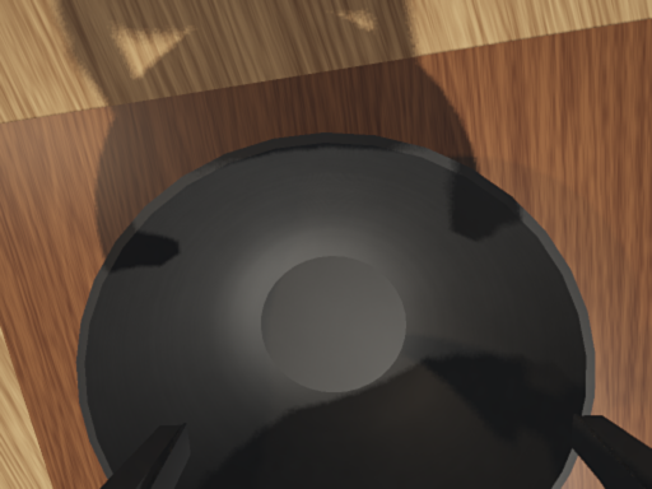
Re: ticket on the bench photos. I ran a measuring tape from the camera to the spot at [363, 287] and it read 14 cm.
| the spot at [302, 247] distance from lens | 13.6 cm |
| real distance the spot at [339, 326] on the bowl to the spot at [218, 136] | 7.8 cm |
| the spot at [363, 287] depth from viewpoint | 14 cm |
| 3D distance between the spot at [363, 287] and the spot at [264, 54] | 8.4 cm |
